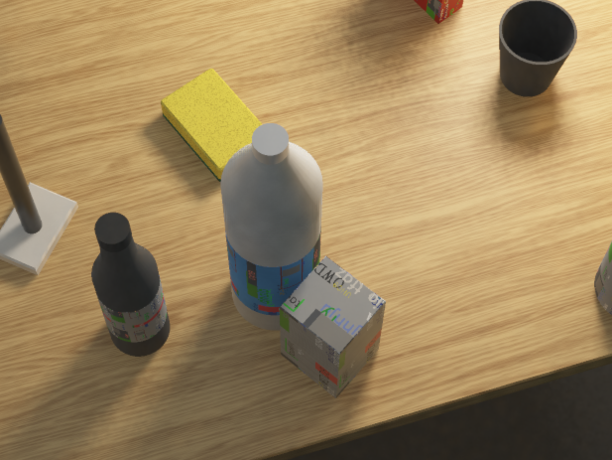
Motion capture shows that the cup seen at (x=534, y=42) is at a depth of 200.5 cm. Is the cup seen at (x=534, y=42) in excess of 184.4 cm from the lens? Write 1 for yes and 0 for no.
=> 1
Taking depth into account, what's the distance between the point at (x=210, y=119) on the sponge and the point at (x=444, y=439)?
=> about 107.8 cm
